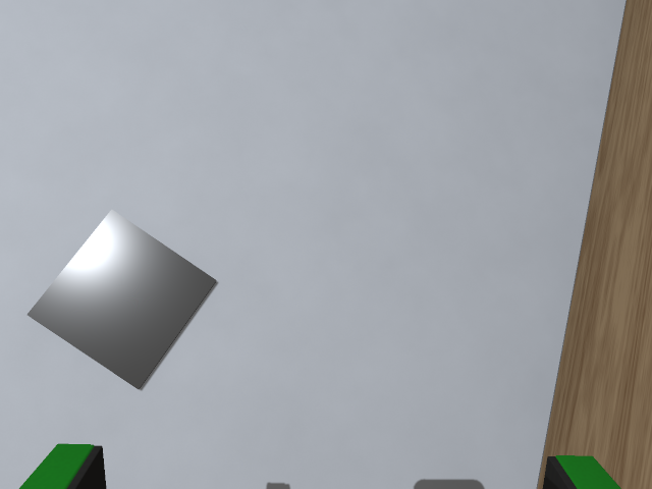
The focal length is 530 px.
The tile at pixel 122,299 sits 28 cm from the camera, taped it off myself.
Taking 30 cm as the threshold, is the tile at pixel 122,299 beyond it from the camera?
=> no
